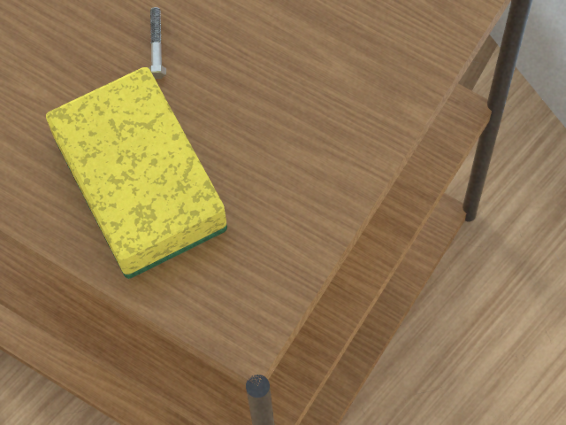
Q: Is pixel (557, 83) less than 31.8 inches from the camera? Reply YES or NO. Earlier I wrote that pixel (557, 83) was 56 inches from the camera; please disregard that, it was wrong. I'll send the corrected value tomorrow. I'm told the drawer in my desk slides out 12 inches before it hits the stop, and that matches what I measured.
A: NO
